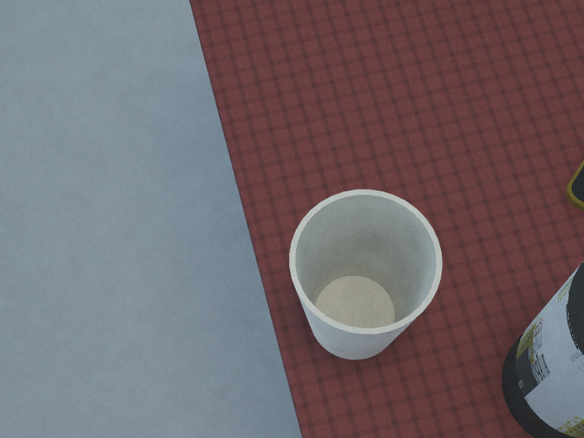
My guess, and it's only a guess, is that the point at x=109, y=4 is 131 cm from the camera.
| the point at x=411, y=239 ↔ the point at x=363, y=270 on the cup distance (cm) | 7 |
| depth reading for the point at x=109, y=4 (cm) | 161.1 |
